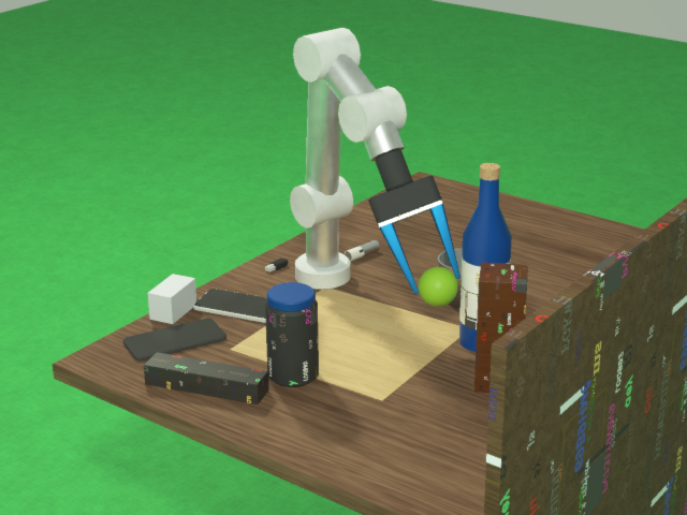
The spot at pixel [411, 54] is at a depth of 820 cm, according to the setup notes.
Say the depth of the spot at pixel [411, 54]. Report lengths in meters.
8.2 m
